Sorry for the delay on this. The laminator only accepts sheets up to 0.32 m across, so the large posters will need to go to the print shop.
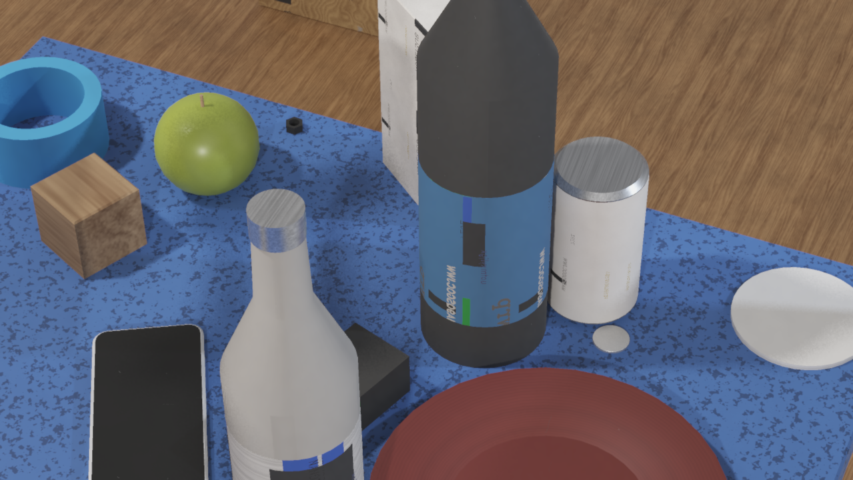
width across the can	0.06 m
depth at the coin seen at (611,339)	1.3 m
